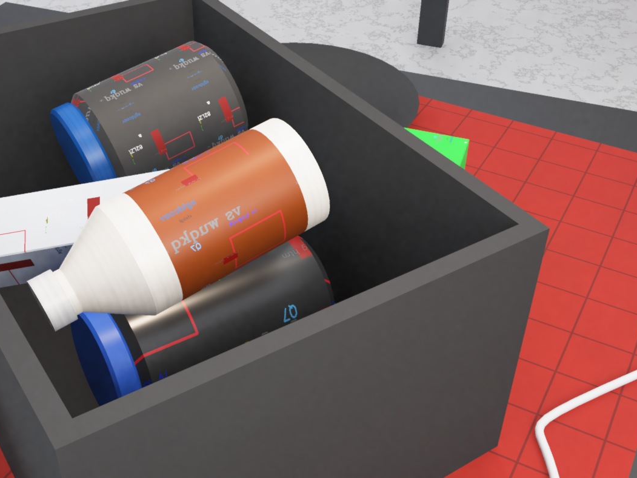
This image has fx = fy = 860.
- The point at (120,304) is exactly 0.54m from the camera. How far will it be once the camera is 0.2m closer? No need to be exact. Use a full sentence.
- That comes to 0.34m.
